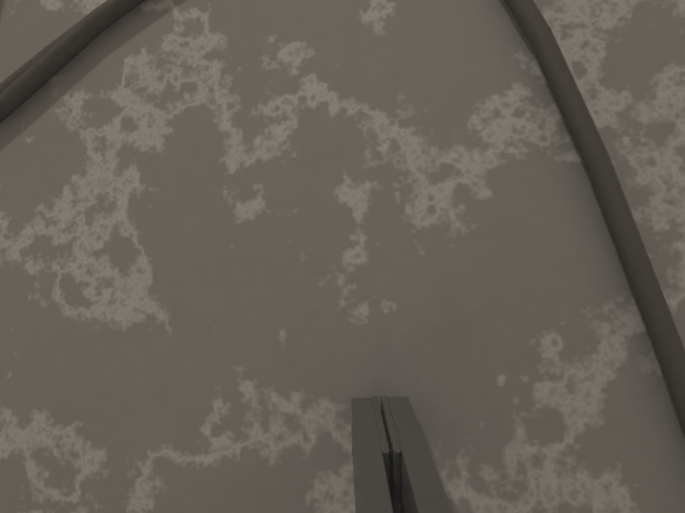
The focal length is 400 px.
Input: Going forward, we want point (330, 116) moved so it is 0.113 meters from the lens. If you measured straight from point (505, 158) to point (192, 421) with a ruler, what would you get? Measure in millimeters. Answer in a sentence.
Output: The distance is about 122 mm.
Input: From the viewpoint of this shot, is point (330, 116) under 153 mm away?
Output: yes
